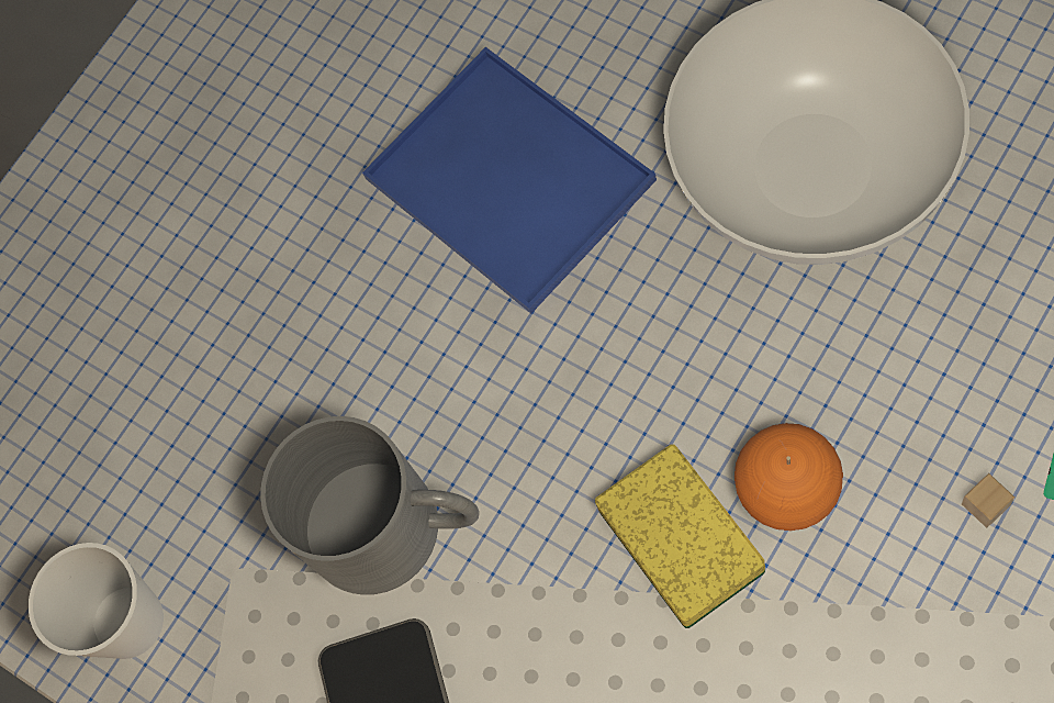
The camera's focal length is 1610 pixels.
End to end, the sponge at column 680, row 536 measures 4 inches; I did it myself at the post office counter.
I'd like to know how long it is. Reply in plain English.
The span of the sponge at column 680, row 536 along its longest direction is 4 inches.
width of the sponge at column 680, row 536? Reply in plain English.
Measured across, the sponge at column 680, row 536 comes to 2.6 inches.
